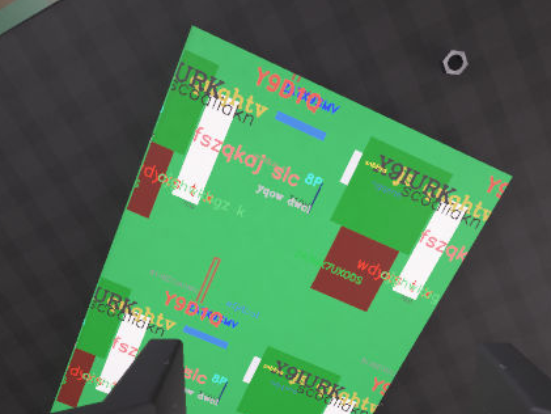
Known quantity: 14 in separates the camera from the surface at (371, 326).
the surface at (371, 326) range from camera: 14 in
